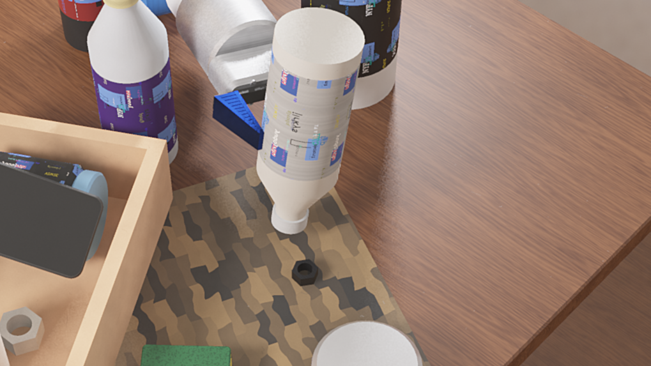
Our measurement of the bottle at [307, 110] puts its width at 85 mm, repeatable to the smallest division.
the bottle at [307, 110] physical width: 85 mm.
